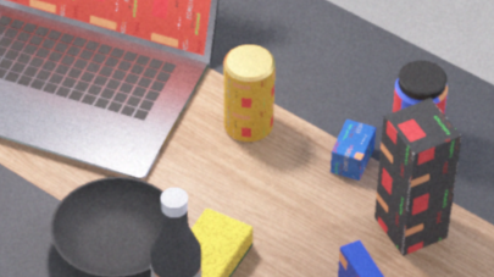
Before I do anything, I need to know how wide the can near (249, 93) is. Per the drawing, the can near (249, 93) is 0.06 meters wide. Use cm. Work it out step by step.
True span = 6.0 cm (given)
So the width is 6.0 cm.
